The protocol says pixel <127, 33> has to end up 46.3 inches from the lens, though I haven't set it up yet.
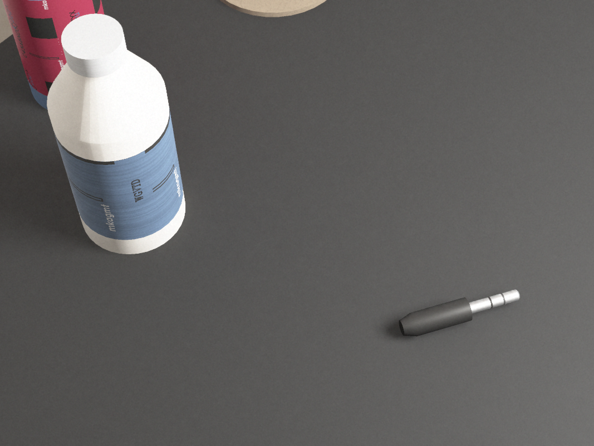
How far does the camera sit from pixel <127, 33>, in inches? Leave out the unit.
29.9
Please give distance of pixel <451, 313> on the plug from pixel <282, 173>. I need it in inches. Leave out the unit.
5.5
